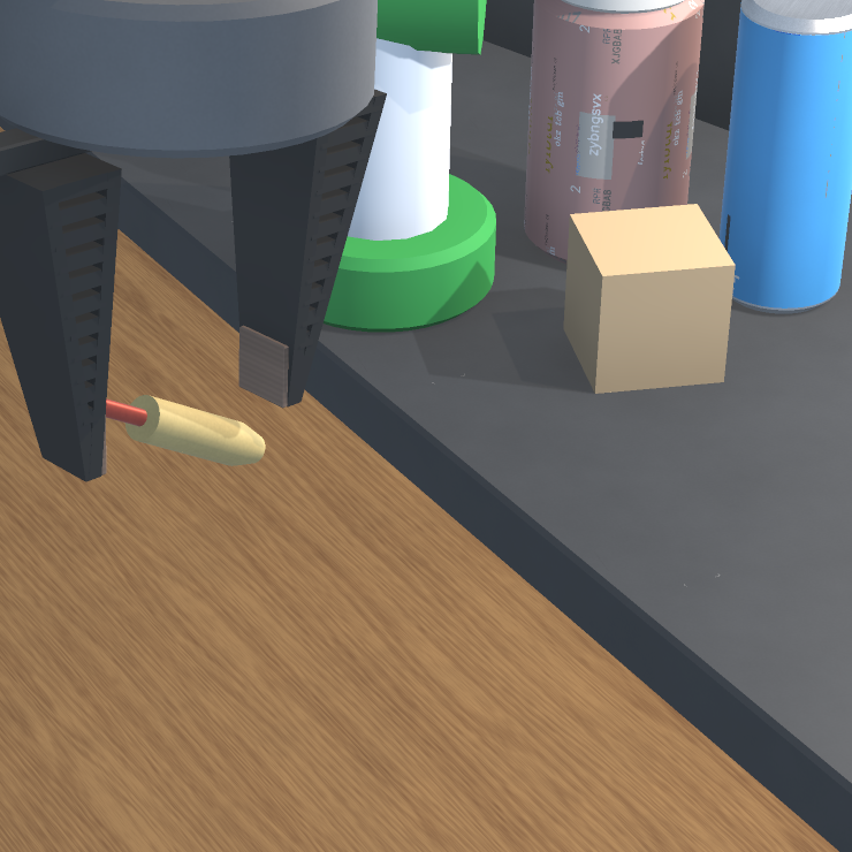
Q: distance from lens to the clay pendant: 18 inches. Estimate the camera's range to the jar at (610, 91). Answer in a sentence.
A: I'd say 42.9 inches.
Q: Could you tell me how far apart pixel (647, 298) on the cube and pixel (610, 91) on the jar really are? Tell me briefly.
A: Looks like 4.2 inches.
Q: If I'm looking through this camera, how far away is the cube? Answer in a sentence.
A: The depth is 40.8 inches.
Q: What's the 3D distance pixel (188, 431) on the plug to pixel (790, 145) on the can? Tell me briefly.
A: Estimated: 21.6 inches.
